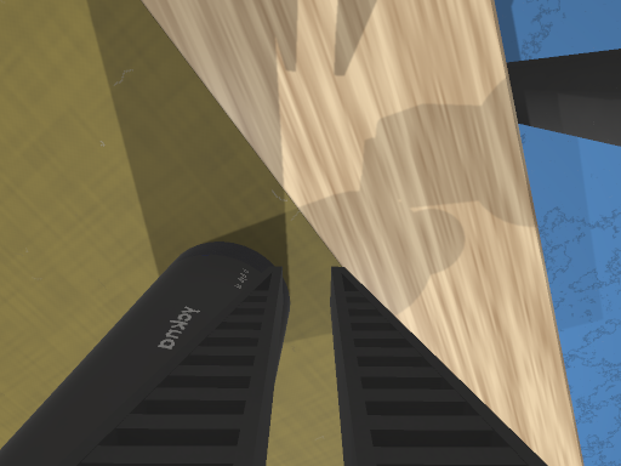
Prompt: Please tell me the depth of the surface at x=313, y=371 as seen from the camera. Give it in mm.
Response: 208

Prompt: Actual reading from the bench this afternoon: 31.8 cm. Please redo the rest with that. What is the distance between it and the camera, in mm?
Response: 318

